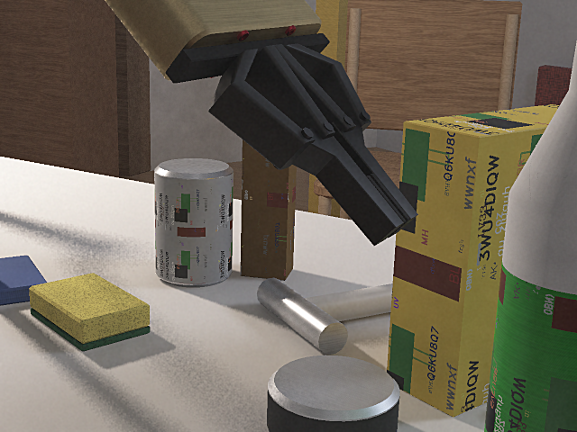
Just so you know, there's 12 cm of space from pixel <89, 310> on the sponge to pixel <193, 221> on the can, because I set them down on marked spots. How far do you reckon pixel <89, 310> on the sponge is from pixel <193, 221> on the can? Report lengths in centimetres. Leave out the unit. 12
